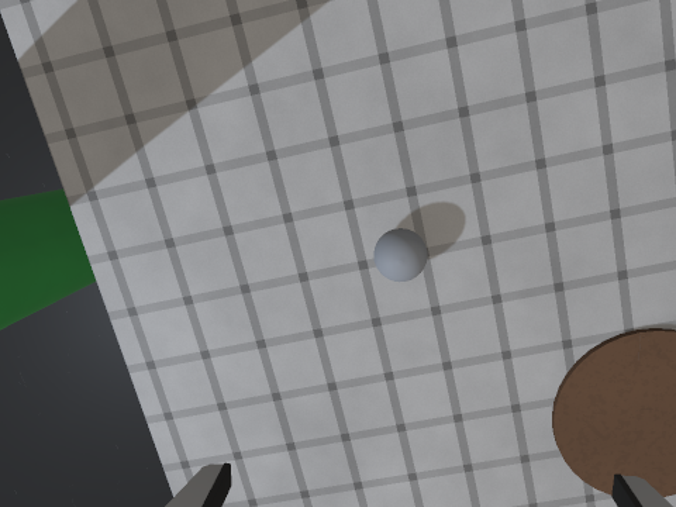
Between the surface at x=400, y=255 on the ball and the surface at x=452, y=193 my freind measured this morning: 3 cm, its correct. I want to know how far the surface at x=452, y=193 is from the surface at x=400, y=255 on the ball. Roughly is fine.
3 cm.

